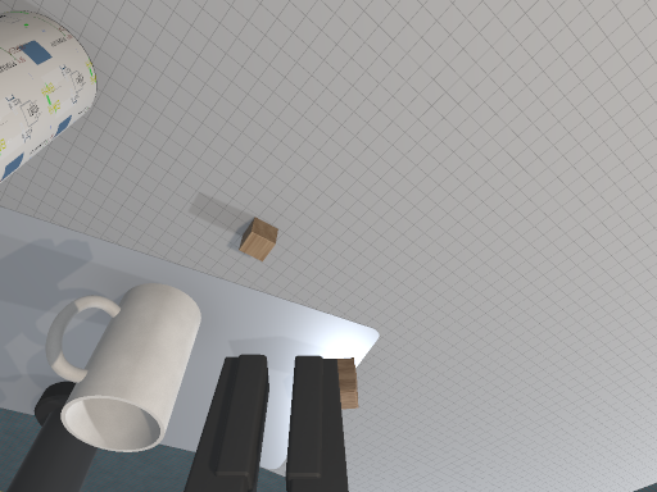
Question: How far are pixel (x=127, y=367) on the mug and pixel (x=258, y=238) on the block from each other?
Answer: about 0.129 m

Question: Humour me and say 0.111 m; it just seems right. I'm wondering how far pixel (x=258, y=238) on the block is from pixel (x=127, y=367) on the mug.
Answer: about 0.129 m

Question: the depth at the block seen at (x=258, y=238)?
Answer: about 0.334 m

